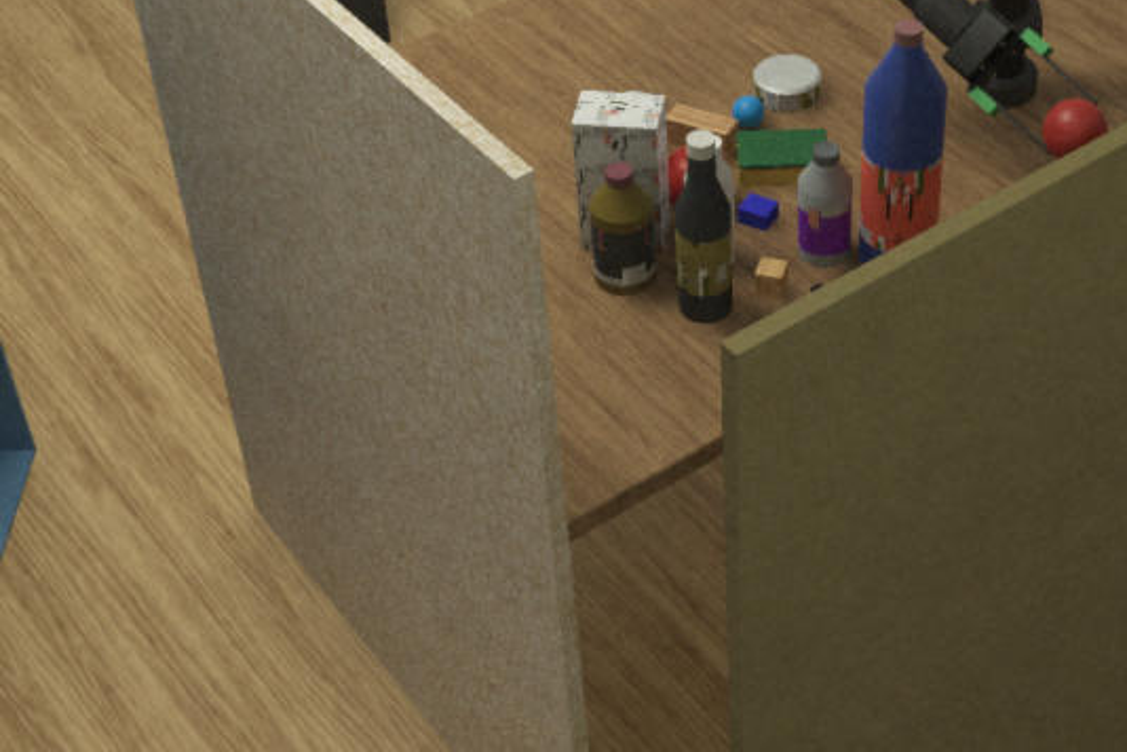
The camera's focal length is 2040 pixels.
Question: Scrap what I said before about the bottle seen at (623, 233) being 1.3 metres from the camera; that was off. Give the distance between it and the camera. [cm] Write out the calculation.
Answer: Physical size: about 6.7 cm
Endpoints: (592, 230), (653, 227)
Size in pixels = sqrt((653 - 592)^2 + (230 - 227)^2) = 61 px
Depth = focal length * physical size / size in pixels = 2040 * 6.7 / 61 = 224.1 cm
